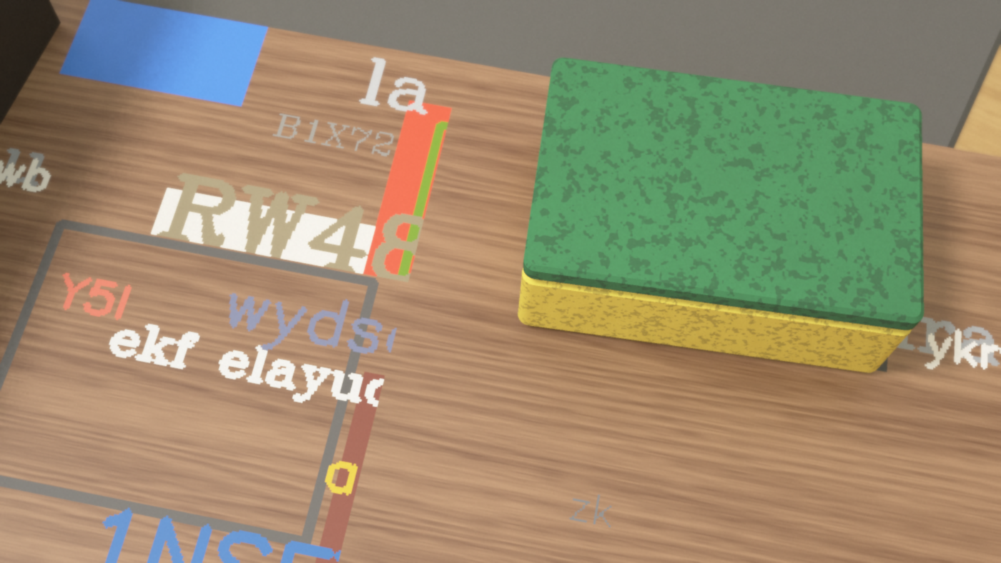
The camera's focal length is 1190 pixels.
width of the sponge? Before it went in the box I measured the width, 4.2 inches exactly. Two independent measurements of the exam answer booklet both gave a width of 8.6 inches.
4.2 inches
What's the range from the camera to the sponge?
around 12.8 inches
